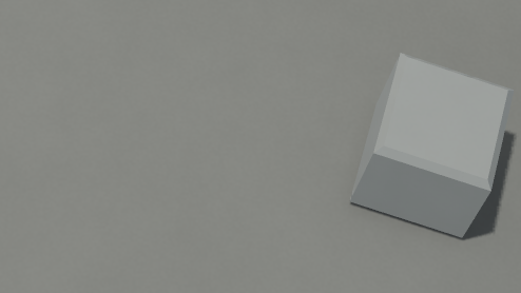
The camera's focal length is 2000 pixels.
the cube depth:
35.8 cm
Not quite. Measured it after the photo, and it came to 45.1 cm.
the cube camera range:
45.1 cm
